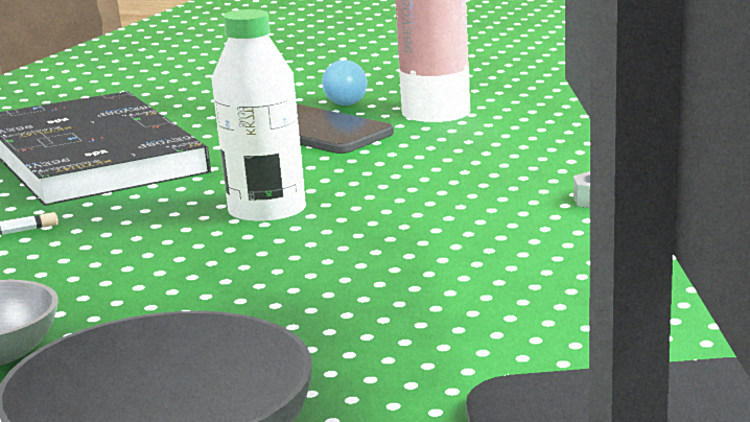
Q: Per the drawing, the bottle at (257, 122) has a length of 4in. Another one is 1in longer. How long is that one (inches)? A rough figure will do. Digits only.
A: 5
